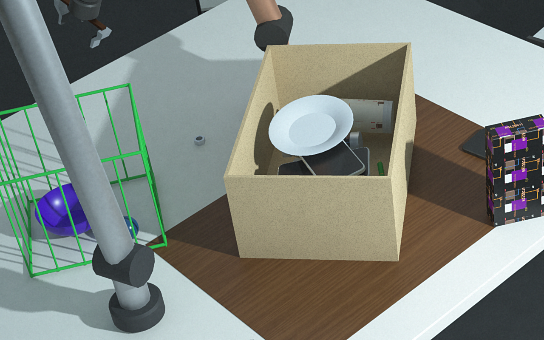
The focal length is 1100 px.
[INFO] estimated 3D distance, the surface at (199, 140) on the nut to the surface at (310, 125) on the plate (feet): 0.9
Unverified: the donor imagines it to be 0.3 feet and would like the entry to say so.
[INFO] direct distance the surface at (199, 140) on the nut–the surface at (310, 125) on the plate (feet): 0.9
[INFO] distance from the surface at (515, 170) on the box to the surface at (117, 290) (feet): 2.1
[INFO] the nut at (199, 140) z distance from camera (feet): 6.8
